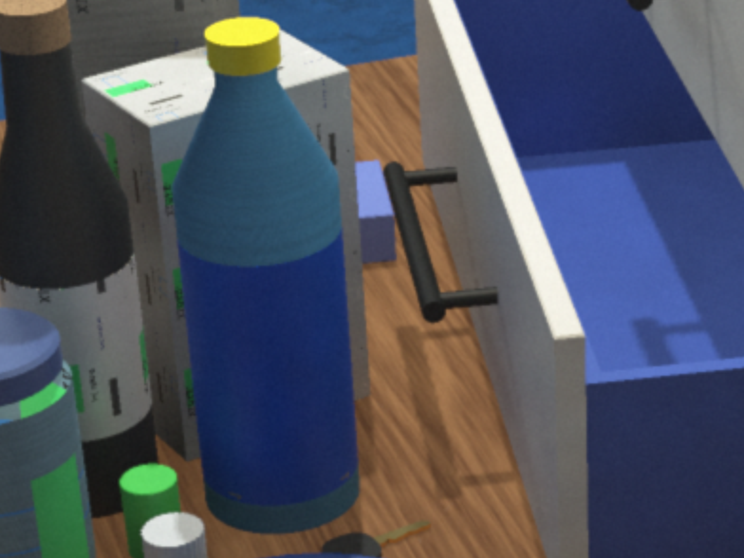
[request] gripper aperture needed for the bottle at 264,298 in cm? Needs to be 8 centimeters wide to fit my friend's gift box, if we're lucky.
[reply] Roughly 6.7 centimeters
